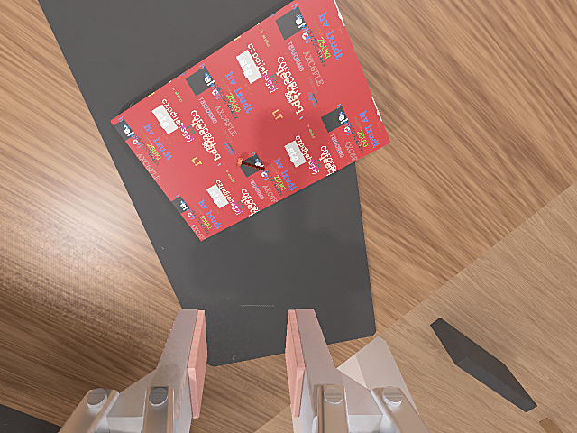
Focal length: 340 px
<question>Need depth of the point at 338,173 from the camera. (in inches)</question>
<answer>Looks like 12.2 inches.</answer>
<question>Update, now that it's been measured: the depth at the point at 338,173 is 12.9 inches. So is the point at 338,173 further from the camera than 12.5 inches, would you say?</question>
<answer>yes</answer>
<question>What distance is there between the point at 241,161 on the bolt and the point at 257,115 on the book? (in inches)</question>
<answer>1.6 inches</answer>
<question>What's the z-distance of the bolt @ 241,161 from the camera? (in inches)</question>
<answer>11.4 inches from the camera.</answer>
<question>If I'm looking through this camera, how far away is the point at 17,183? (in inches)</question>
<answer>It's 11.8 inches away.</answer>
